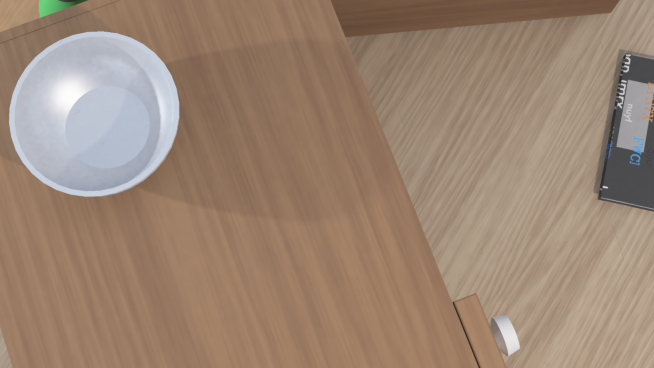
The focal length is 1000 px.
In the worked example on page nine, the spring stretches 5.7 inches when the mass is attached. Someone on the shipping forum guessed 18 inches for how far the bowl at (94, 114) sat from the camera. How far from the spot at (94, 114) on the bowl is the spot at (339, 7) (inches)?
Close to 9.3 inches.
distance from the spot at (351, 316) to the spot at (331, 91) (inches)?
Roughly 5.3 inches in a straight line.
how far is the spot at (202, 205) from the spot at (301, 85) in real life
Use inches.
~3.6 inches
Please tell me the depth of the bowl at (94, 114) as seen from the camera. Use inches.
That's 23.4 inches.
